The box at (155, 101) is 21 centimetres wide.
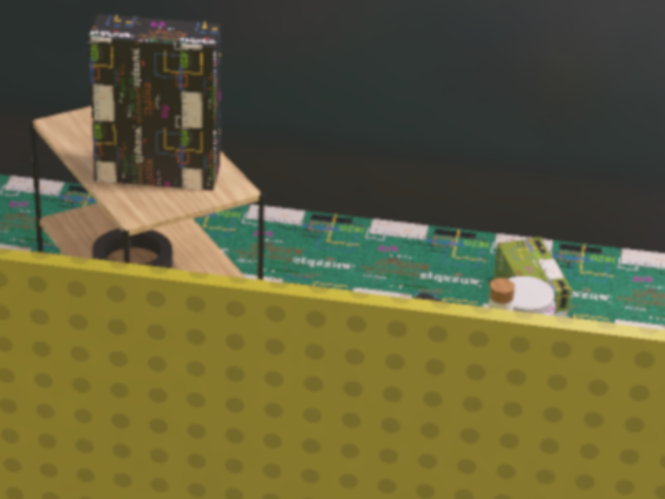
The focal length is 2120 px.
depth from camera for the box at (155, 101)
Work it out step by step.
Real size = 21.0 cm (your figure)
Edge pixels: (92, 102), (219, 102)
Size in pixels = 219 - 92 = 127 px
Distance = focal length × real size / size in pixels = 2120 × 21.0 / 127 = 350.6 cm
